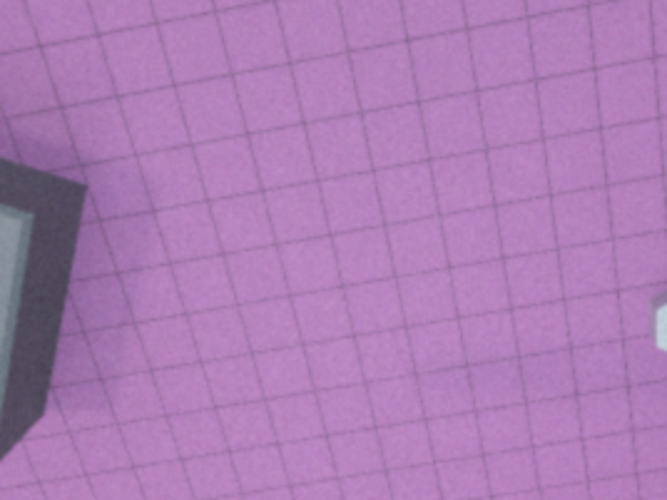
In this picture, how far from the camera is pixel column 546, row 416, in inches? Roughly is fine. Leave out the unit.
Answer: 7
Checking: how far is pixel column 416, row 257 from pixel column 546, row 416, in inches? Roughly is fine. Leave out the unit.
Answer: 2
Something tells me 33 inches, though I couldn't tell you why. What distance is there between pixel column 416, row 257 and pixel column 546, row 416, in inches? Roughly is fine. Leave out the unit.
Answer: 2
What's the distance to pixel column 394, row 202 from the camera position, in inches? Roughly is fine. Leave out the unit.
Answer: 6
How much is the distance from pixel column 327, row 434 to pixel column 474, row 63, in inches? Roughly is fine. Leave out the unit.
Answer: 3
